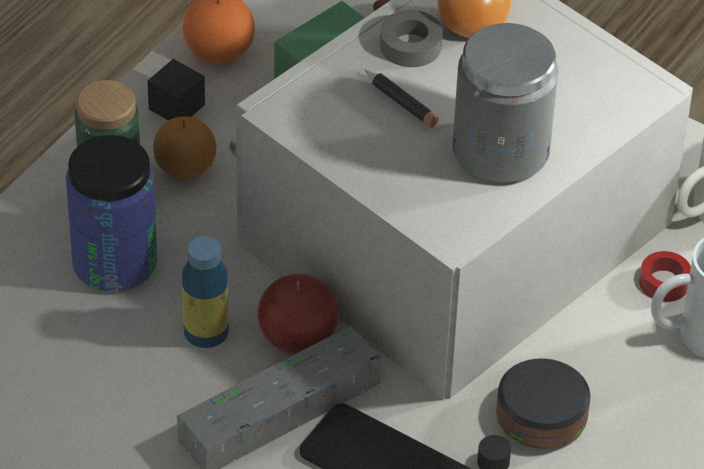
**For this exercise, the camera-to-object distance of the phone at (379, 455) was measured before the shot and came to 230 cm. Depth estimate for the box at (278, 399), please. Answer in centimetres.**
230 cm

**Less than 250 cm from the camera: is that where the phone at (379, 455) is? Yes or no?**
Yes

